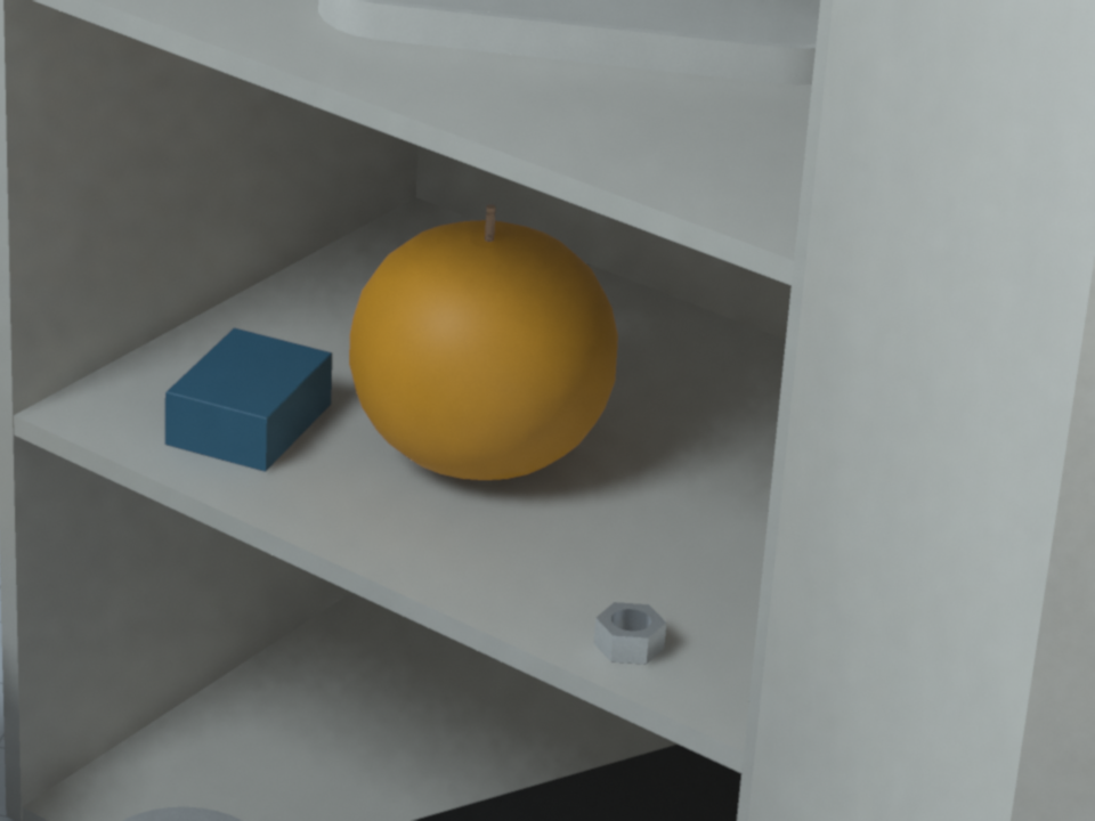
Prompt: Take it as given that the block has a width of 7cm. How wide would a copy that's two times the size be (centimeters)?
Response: 14

